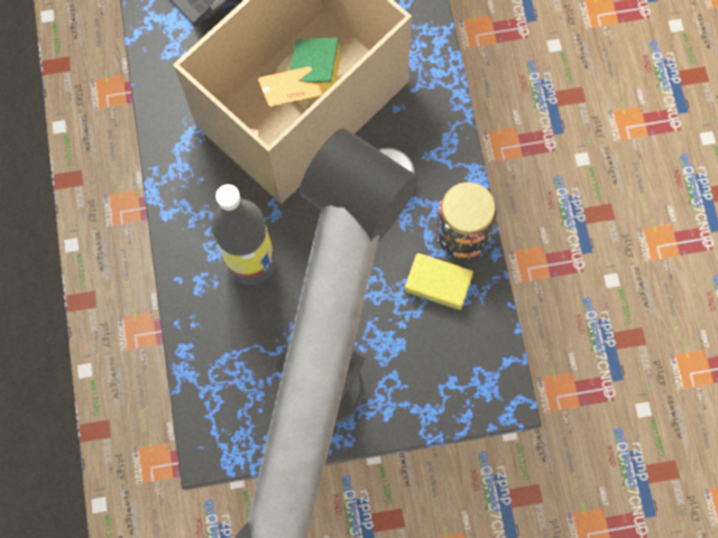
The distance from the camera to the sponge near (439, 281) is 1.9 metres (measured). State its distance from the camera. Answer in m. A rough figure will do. 1.9
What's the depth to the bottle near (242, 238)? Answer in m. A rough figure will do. 1.7
